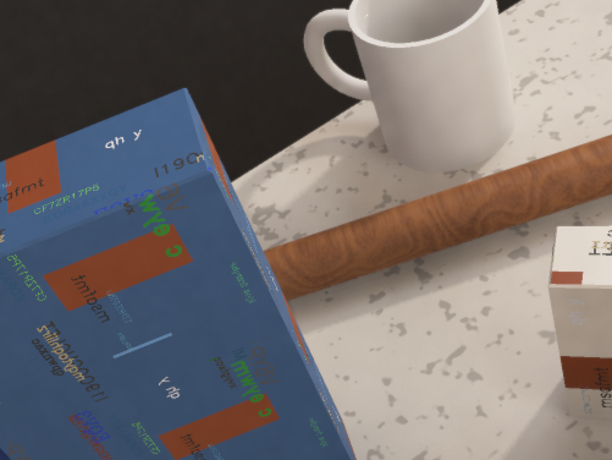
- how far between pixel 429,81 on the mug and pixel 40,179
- Just about 22.1 cm.
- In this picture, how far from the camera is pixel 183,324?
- Depth: 28.4 cm.
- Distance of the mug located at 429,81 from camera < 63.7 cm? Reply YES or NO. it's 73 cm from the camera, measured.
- NO.
